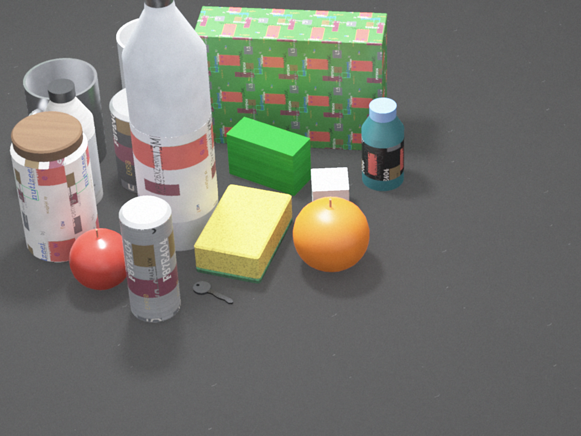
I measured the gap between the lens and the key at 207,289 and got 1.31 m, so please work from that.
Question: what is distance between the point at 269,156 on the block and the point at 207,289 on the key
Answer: 0.14 m

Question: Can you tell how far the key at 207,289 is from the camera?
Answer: 1.31 m

